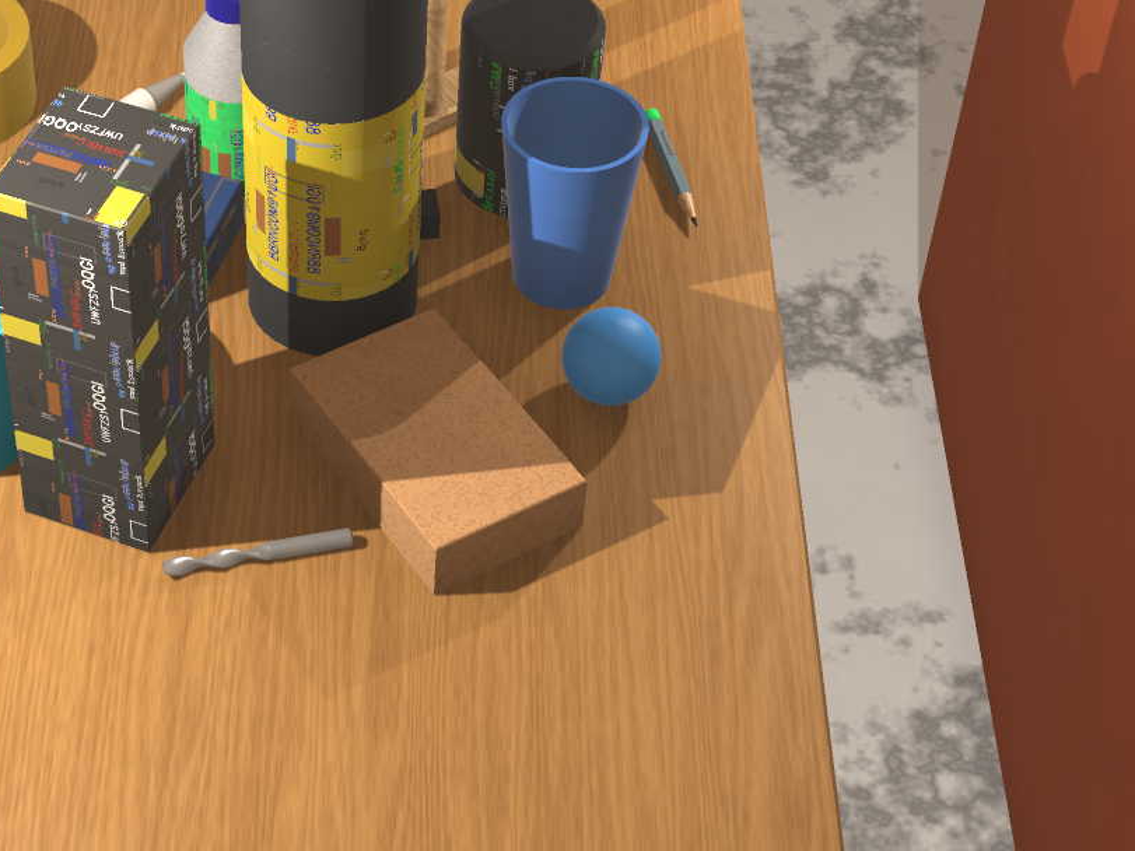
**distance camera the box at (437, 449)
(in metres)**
1.23

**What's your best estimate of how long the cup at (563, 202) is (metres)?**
0.12

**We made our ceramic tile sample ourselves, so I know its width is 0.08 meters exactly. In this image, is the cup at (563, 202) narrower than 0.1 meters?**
yes

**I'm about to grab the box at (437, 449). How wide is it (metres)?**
0.09

